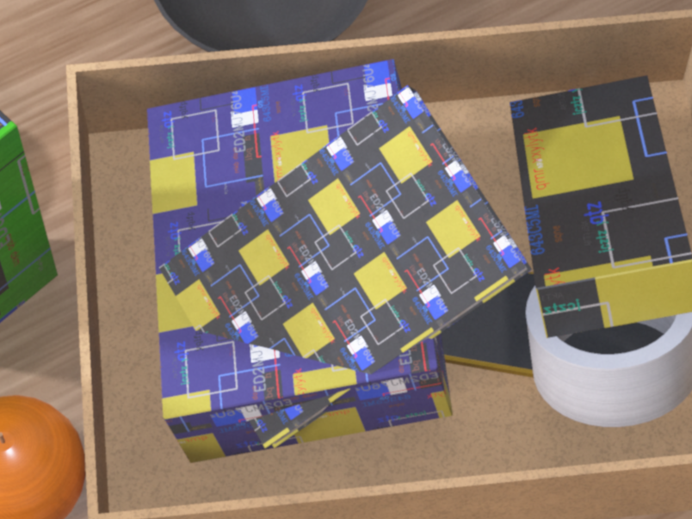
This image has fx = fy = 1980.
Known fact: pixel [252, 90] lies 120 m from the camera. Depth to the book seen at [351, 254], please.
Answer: 109.8 centimeters
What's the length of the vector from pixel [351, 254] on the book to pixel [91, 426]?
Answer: 17.3 centimeters
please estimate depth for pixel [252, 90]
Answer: That 120 m doesn't fit this picture. I'd estimate 120.9 centimeters.
